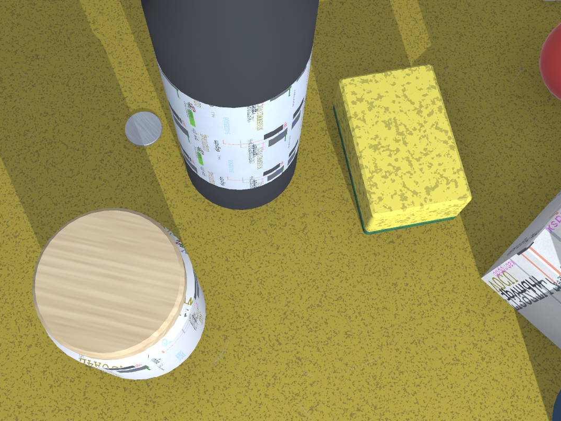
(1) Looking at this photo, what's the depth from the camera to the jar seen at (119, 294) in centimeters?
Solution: 32.6 centimetres
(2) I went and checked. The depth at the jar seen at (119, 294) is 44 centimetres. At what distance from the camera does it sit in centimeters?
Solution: 44 centimetres
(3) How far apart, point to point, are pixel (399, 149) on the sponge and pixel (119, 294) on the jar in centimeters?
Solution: 26.7 centimetres
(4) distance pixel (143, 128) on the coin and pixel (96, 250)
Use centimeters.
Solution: 20.7 centimetres
